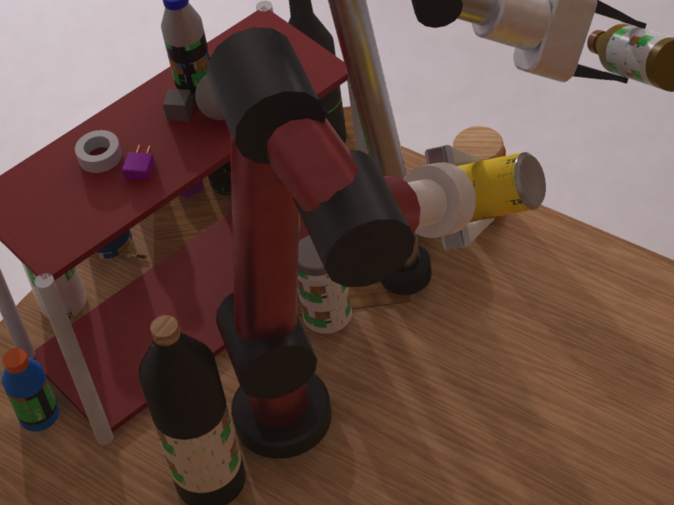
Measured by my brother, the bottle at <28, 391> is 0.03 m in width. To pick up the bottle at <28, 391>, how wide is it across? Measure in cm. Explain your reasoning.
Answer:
Real size: about 3.0 cm (as stated)
No estimate is needed, so the answer is 3.0 cm.
